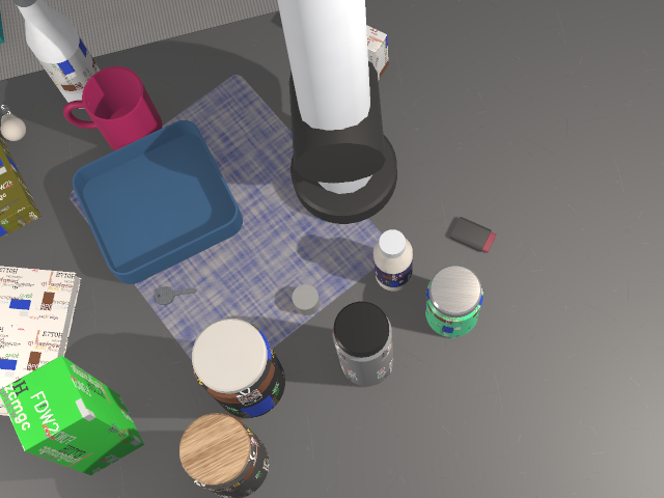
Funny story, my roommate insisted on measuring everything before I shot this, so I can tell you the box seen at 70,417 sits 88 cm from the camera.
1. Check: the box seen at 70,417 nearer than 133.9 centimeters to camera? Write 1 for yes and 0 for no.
1
